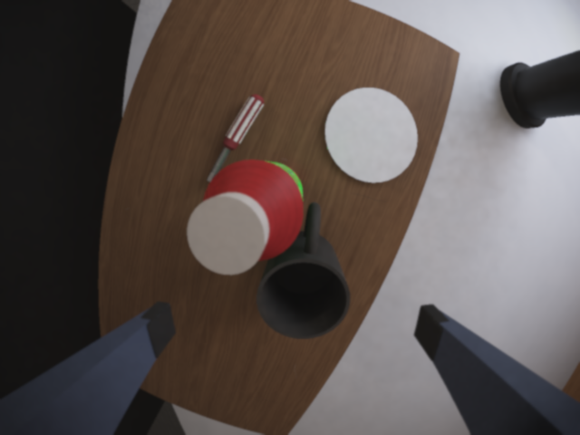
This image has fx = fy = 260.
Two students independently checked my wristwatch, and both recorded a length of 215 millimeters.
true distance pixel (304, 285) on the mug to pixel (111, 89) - 738 millimeters
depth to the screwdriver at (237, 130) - 235 millimeters
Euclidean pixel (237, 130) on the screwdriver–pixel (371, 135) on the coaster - 132 millimeters
